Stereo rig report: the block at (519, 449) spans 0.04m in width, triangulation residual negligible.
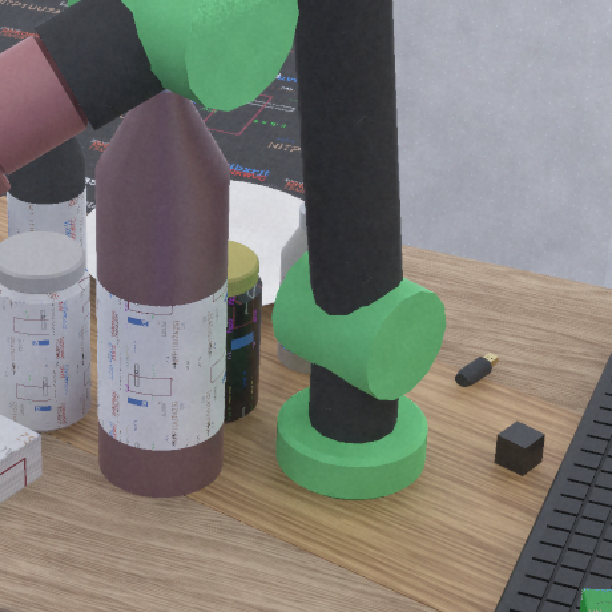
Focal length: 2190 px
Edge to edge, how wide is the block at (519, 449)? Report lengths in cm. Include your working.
Actual span: about 4.0 cm (given)
No estimate is needed, so the answer is 4.0 cm.
